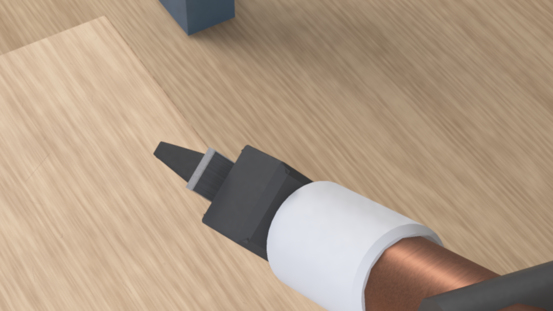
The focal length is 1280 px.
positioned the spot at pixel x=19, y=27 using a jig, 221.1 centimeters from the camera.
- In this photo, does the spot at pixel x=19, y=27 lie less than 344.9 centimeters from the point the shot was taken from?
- Yes.
